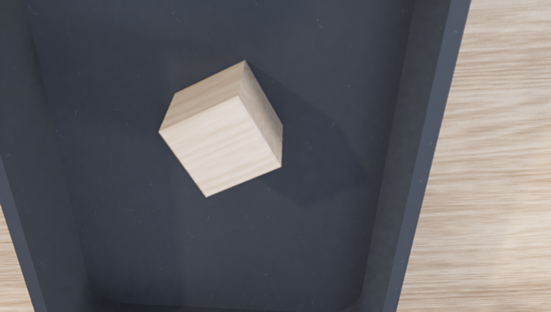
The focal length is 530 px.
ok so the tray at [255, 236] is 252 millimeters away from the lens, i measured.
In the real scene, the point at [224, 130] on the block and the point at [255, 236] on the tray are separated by 84 millimeters, point to point.
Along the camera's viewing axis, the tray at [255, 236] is 252 millimeters out.
